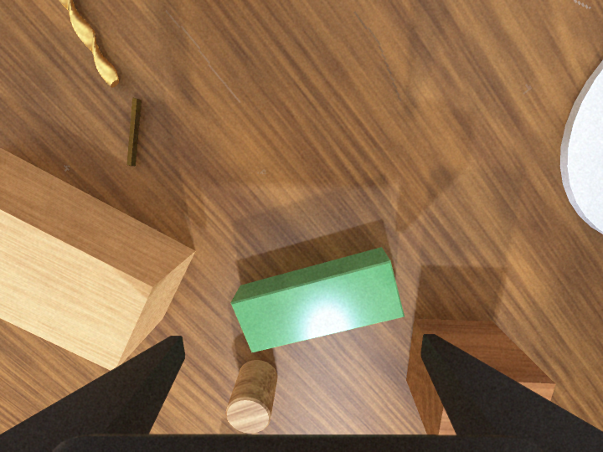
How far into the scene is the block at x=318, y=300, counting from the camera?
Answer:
~13.3 centimeters
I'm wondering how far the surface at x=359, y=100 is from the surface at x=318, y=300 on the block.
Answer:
~9.5 centimeters
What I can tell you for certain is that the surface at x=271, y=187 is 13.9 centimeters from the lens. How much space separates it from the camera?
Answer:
13.9 centimeters
